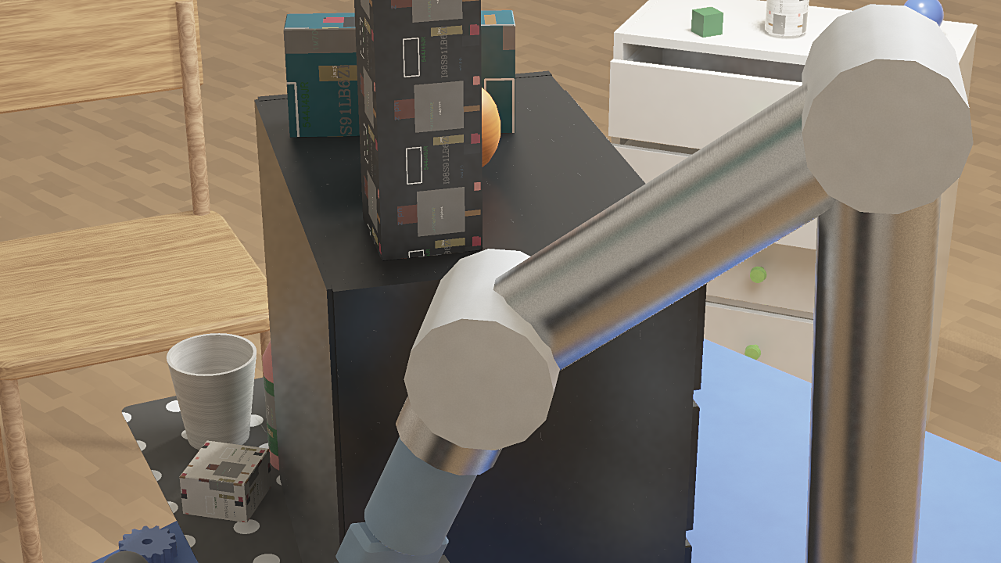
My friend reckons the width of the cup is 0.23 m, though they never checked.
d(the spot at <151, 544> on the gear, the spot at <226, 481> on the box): 0.09 m.
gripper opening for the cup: 0.07 m.
